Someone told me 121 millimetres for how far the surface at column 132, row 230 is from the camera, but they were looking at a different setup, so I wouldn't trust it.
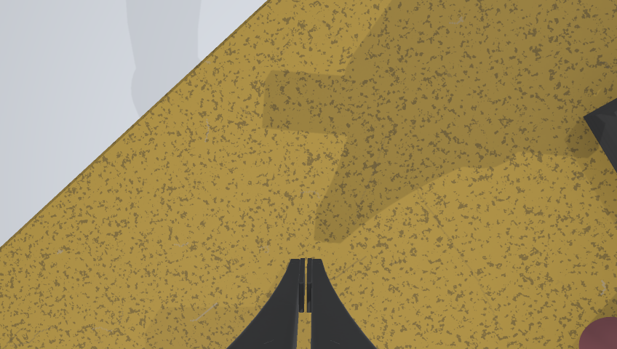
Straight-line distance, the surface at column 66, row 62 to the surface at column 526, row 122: 1128 millimetres.
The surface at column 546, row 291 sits 160 millimetres from the camera.
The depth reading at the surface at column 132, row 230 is 180 millimetres.
